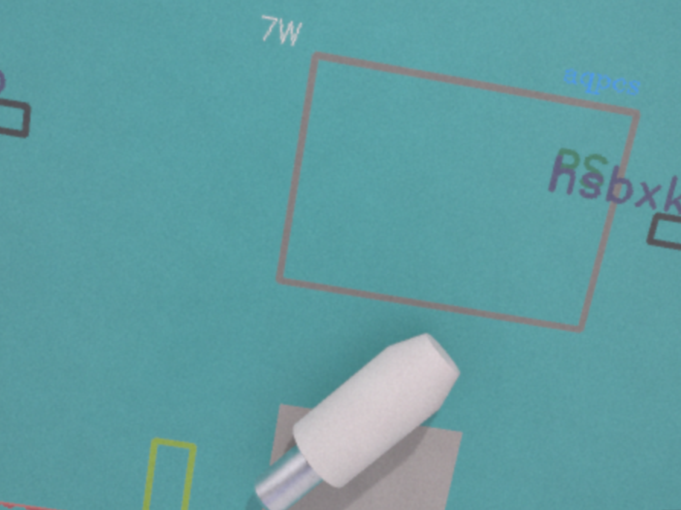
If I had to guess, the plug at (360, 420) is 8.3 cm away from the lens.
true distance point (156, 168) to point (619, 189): 8.5 cm
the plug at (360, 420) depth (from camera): 13.1 cm
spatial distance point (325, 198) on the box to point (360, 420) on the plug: 4 cm
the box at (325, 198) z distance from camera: 13.6 cm
